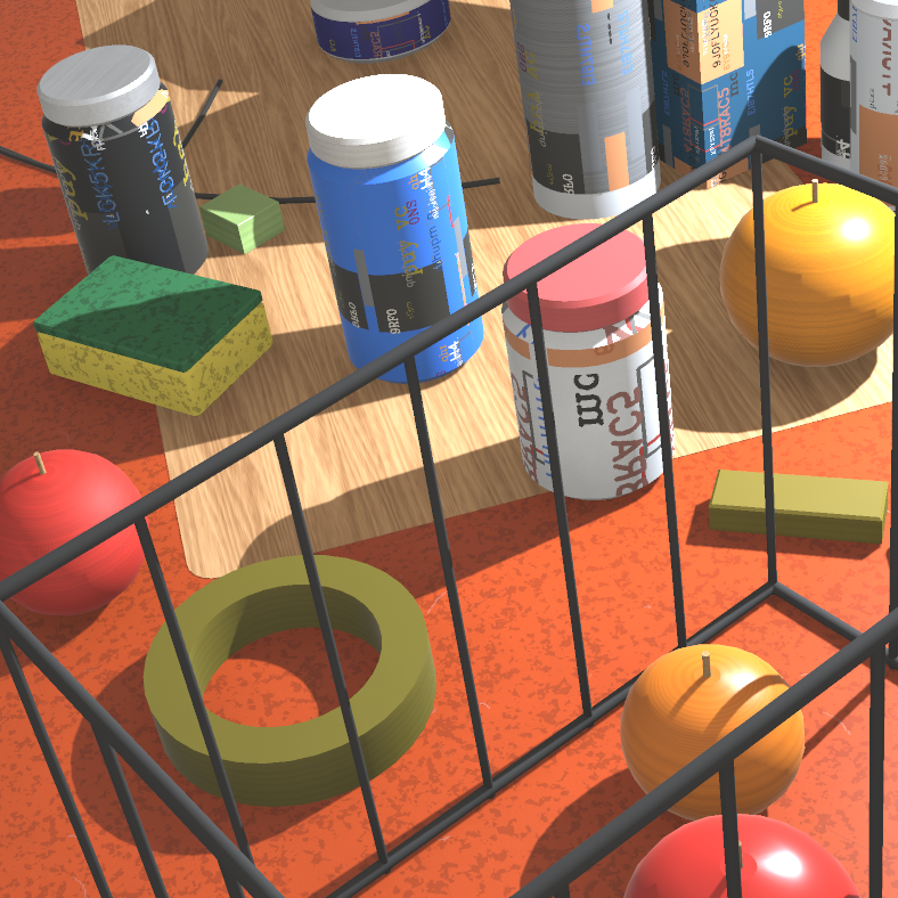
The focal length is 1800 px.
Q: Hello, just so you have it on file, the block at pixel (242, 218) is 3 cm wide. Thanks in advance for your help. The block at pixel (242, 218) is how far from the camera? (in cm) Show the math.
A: True span ≈ 3.0 cm, as given
Edges: (212, 236), (273, 199)
Span in pixels = √((273 − 212)² + (236 − 199)²) = 71 px
Depth = focal length × true span / span in pixels = 1800 × 3.0 / 71 = 76.1 cm
